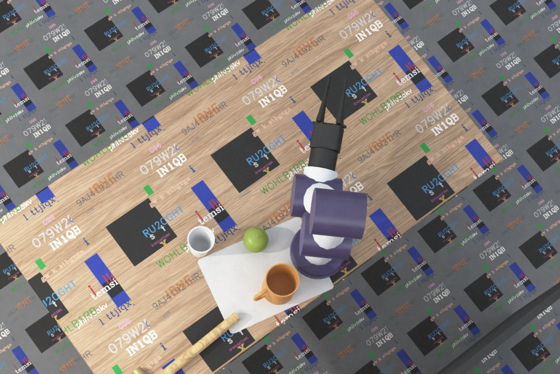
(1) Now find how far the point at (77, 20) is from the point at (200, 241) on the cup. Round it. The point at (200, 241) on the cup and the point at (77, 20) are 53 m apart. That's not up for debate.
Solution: That 53 m doesn't fit this picture. I'd estimate 1.3 m.
